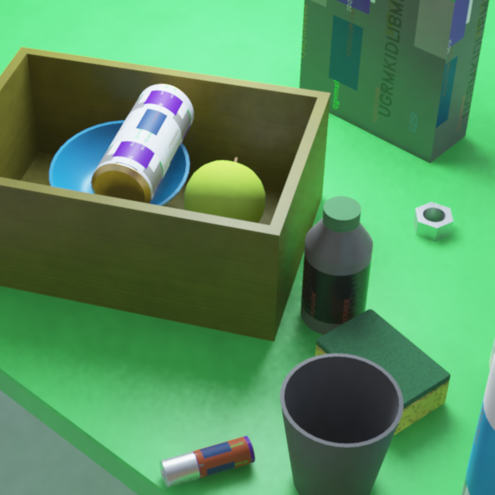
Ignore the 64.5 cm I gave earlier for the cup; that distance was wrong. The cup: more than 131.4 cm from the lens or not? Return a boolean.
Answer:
false
